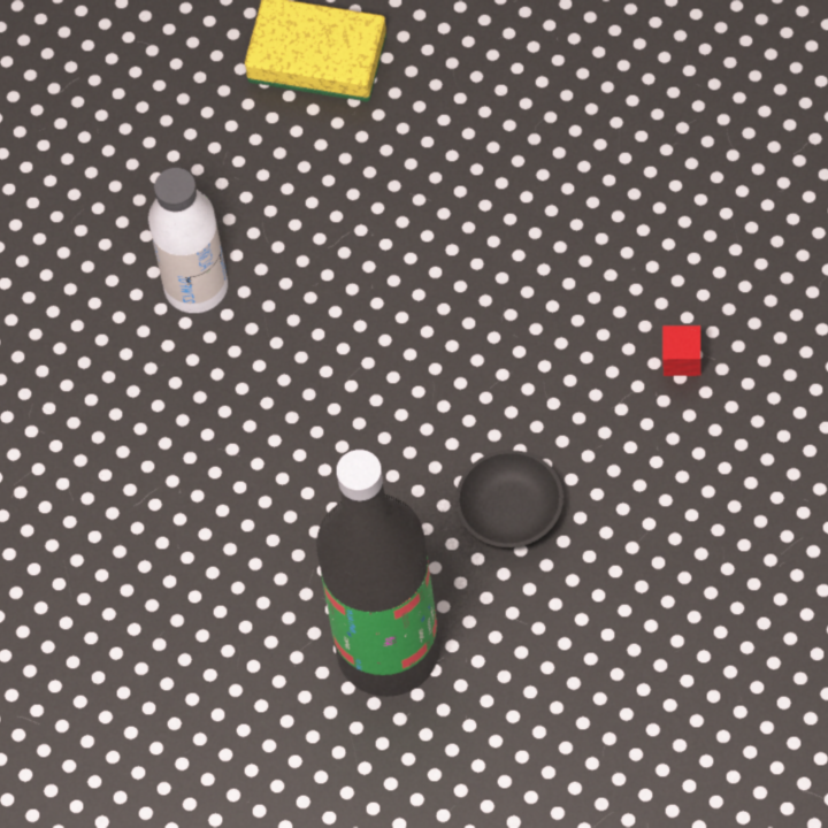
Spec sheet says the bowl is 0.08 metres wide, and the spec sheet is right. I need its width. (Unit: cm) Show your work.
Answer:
Physical span = 8.0 cm (your figure)
There's nothing to calculate: the width is 8.0 cm.
